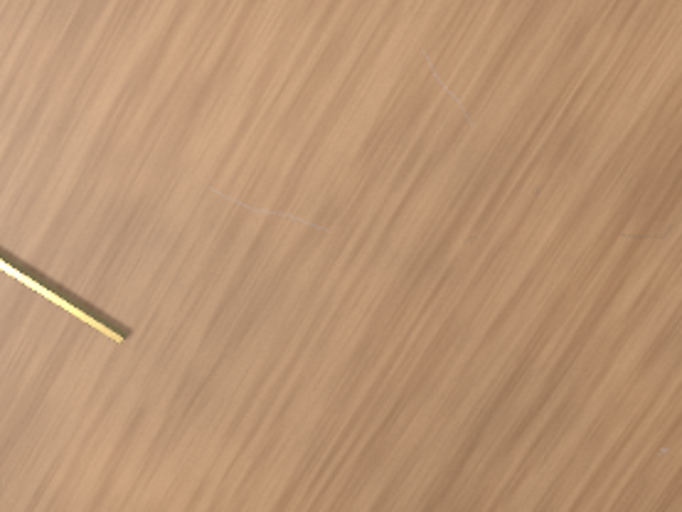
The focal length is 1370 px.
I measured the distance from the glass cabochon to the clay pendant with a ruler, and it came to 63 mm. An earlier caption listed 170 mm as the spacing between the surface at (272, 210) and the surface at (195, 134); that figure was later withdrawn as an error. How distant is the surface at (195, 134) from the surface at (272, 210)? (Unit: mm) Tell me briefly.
Straight line: 26 mm.
